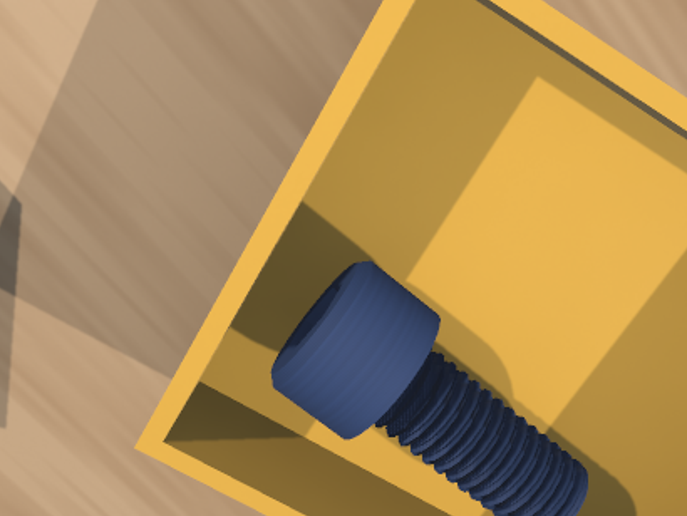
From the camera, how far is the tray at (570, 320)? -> 0.167 m
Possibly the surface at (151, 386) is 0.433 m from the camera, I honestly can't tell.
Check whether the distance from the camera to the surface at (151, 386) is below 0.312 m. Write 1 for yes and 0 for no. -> 1
